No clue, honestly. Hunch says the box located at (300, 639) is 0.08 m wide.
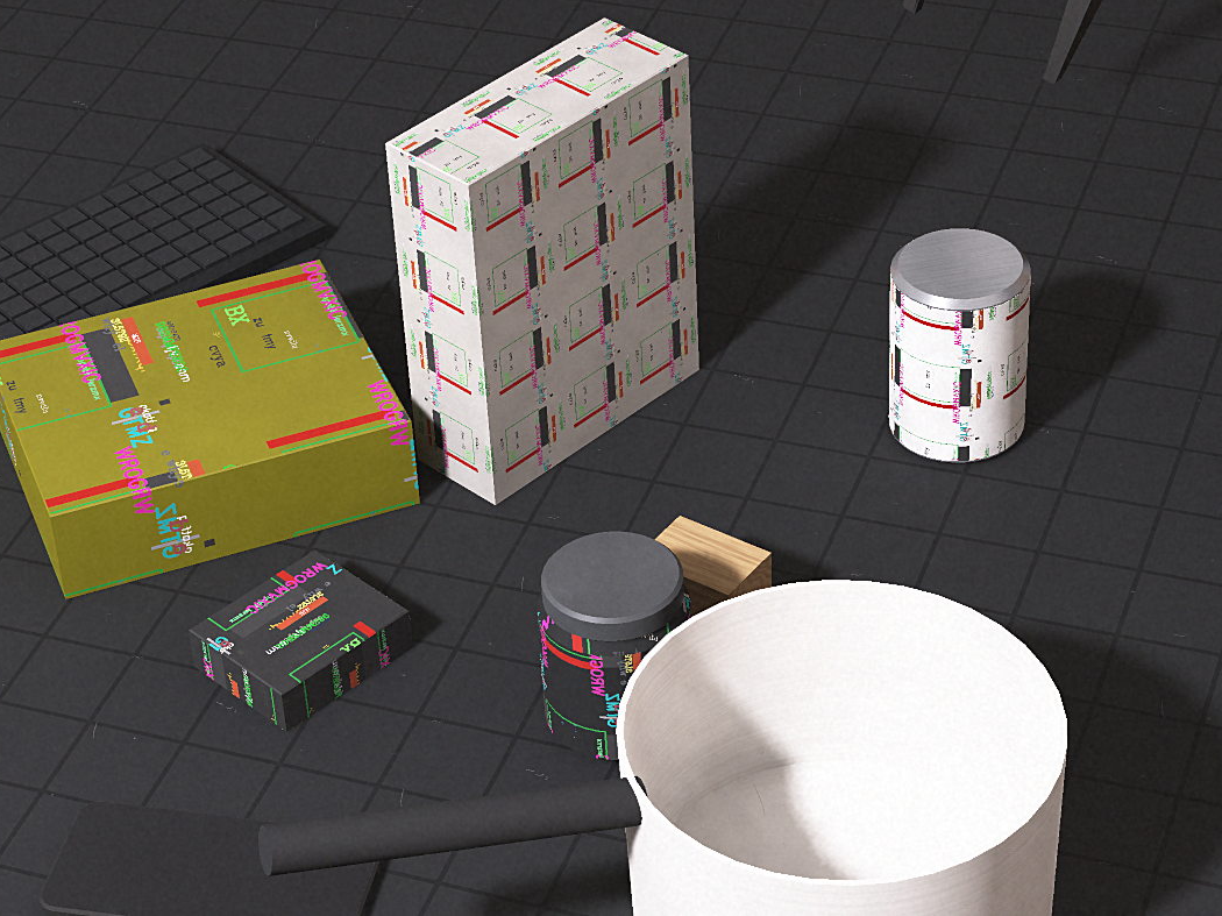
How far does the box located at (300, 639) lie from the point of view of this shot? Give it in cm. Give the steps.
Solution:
Actual size ≈ 9.3 cm
Endpoints: (226, 688), (375, 589)
Size in the image = √((375 - 226)² + (688 - 589)²) = 179 px
Focal length ≈ 3280 px
Depth = focal length · actual size / size in the image = 3280 · 9.3 / 179 = 170.4 cm
